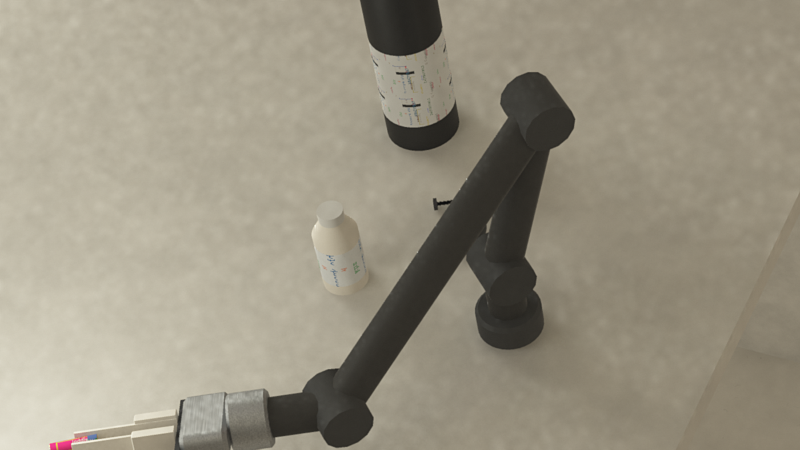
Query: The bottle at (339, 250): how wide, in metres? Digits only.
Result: 0.05
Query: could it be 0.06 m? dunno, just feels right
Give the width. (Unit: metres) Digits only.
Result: 0.05
